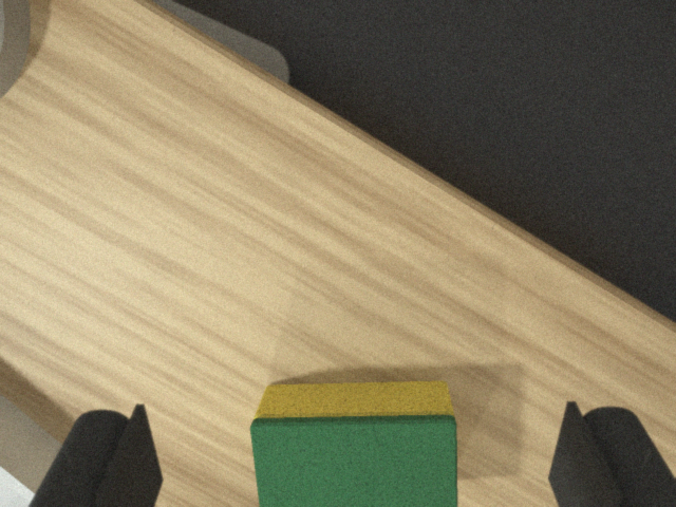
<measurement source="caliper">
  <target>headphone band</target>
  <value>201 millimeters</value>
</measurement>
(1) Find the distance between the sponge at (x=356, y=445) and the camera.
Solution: approximately 236 millimeters
